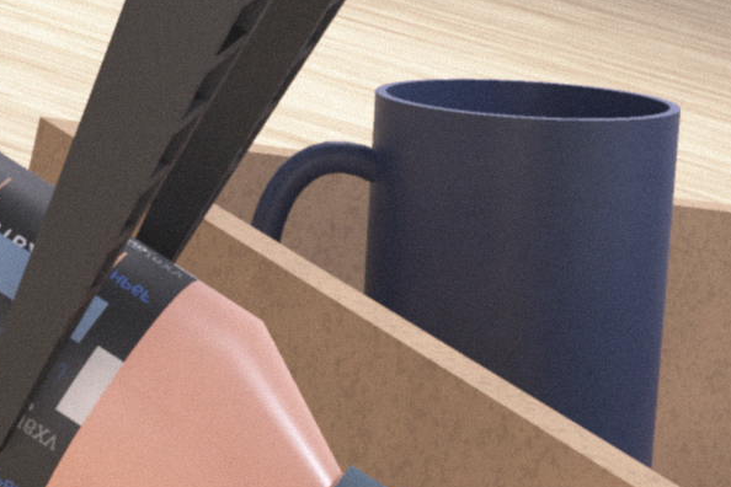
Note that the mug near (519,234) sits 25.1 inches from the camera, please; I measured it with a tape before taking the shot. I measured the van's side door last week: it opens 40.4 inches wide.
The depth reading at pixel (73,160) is 13.2 inches.
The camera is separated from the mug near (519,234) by 25.1 inches.
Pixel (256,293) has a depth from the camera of 23.8 inches.
